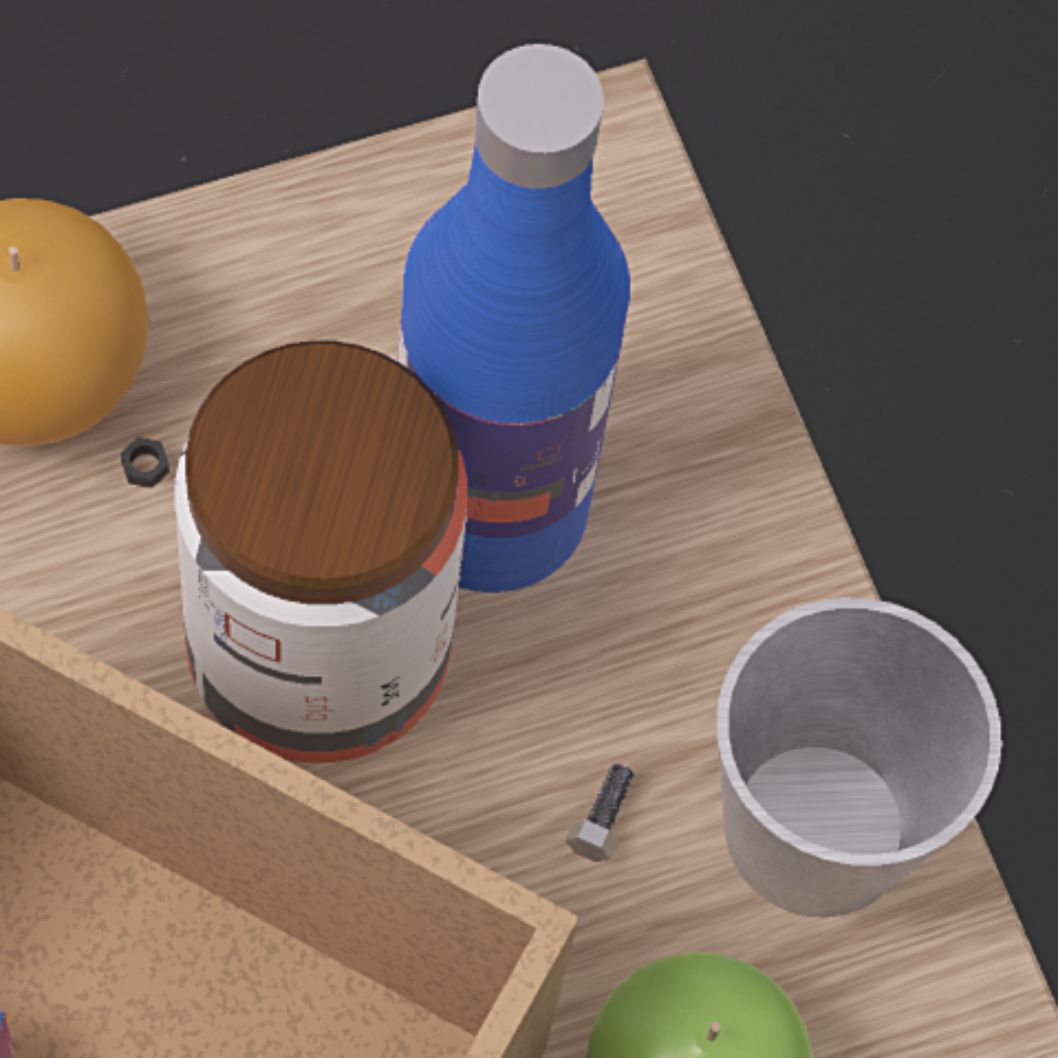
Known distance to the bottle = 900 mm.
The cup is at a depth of 1025 mm.
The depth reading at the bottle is 900 mm.
